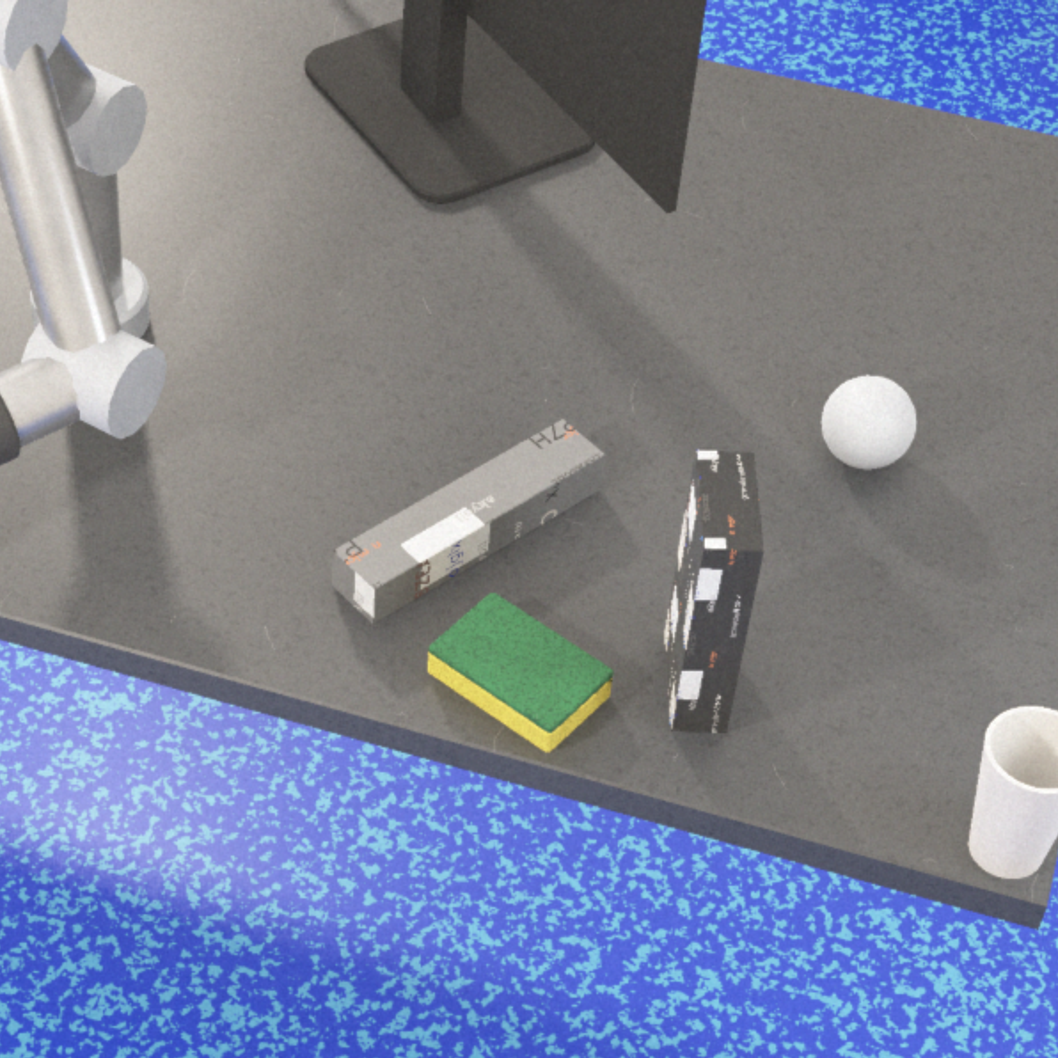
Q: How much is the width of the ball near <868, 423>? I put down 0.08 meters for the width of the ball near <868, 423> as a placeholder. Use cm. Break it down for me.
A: Depth ~ 188.2 cm
Endpoints: (822, 422), (915, 422)
Apparent span = 915 - 822 = 93 px
Focal length ~ 2650 px
Actual span = depth * apparent span / focal length = 188.2 * 93 / 2650 = 6.6 cm
